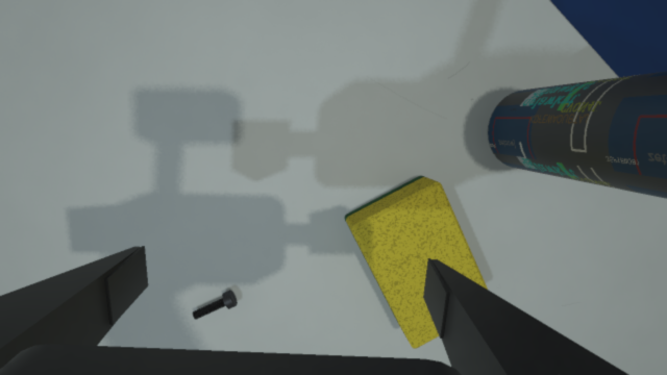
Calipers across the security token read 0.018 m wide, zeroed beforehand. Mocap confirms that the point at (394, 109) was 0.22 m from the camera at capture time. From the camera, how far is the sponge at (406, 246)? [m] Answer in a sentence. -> The depth is 0.206 m.
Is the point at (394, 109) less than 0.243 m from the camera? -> yes
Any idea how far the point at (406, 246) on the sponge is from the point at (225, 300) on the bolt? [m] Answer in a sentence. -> I get 0.105 m.
